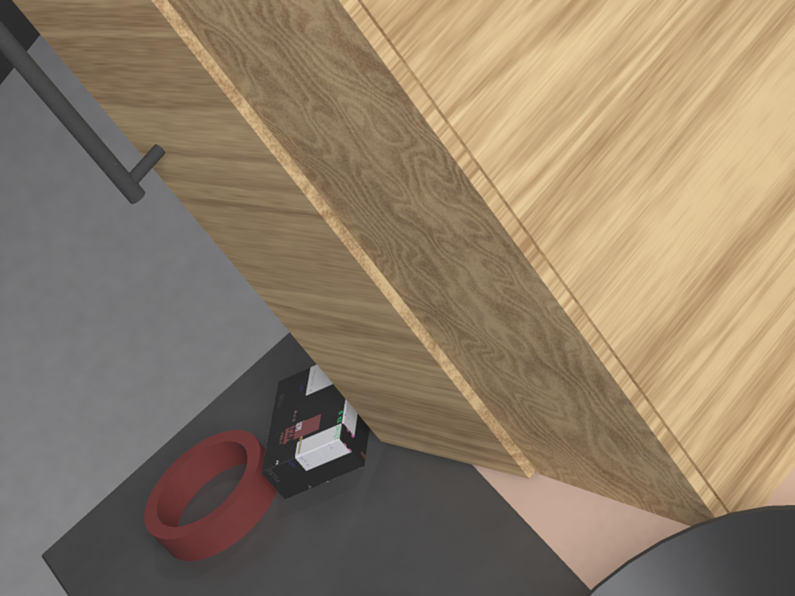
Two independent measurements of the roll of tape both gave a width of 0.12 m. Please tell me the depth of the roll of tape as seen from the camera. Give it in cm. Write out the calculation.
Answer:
Real size ≈ 12.0 cm (given)
Edges: (162, 545), (262, 446)
Apparent size = √((262 - 162)² + (545 - 446)²) = 141 px
Focal length ≈ 2100 px
Depth = focal length · real size / apparent size = 2100 · 12.0 / 141 = 178.7 cm
